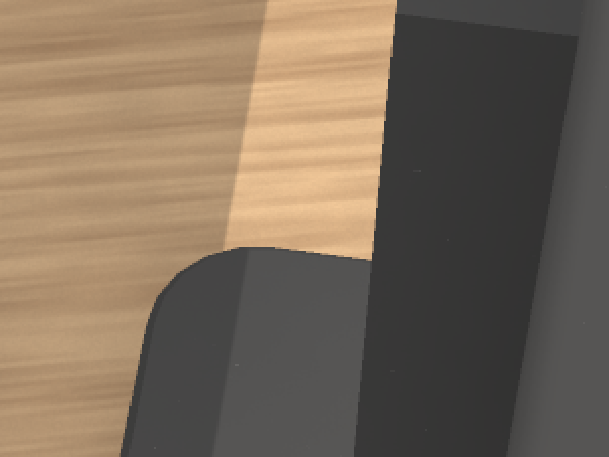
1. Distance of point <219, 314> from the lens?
About 723 millimeters.
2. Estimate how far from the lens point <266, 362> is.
About 716 millimeters.
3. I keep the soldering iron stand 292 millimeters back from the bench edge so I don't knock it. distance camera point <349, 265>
About 732 millimeters.
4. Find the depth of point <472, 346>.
About 500 millimeters.
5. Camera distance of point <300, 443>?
About 705 millimeters.
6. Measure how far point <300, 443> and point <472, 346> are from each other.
About 209 millimeters.
